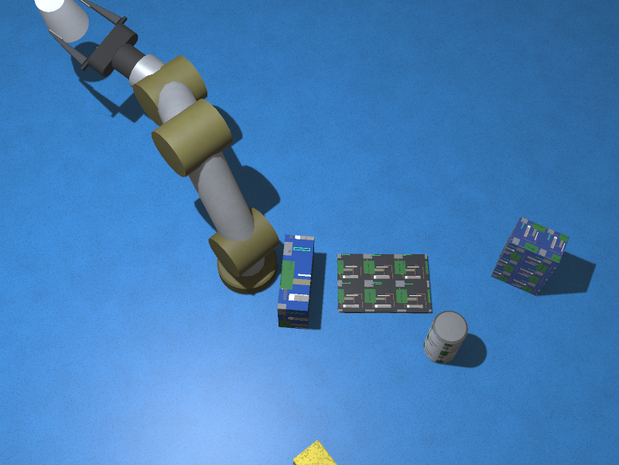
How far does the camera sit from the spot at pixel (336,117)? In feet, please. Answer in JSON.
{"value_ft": 5.7}
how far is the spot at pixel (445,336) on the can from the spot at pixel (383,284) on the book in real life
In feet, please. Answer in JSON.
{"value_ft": 0.7}
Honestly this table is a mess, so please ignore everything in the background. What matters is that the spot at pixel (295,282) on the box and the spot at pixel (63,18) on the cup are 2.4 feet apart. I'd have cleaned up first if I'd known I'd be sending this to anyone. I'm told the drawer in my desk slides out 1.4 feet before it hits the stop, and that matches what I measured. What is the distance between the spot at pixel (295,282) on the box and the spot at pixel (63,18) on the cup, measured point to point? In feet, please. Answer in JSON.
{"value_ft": 2.4}
